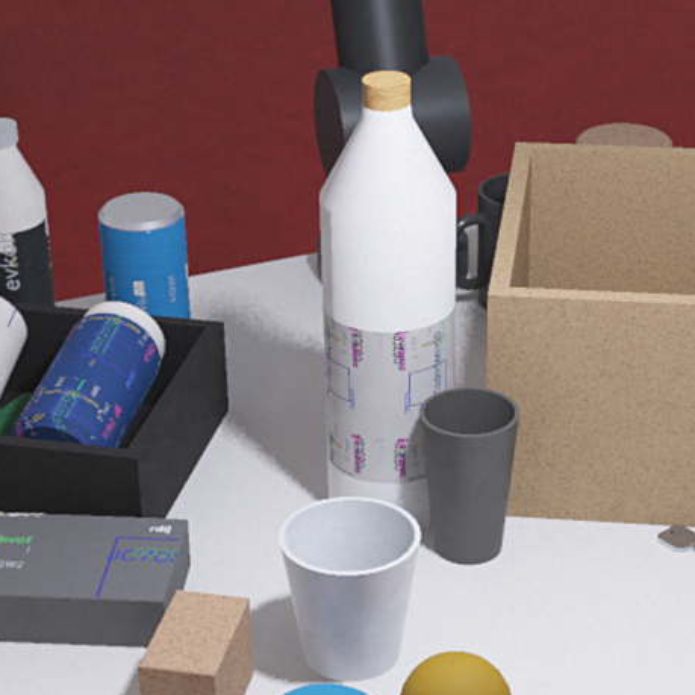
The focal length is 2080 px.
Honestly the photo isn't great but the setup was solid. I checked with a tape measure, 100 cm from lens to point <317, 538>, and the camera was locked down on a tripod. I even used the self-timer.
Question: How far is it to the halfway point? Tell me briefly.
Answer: It works out to 50 cm.

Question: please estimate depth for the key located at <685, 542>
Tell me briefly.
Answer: It's 107.7 cm away.

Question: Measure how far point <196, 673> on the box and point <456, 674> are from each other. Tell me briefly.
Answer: I get 11.5 cm.

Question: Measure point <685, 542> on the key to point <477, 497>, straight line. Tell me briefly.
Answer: Straight line: 11.8 cm.

